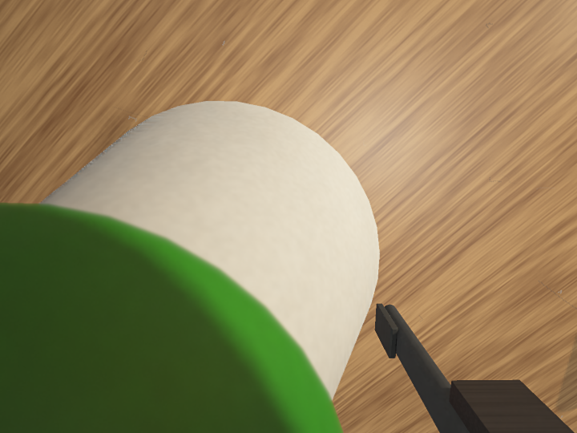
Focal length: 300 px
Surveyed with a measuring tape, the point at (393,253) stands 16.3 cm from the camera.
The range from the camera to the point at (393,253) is 16.3 cm.
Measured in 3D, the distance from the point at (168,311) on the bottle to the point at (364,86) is 16 cm.
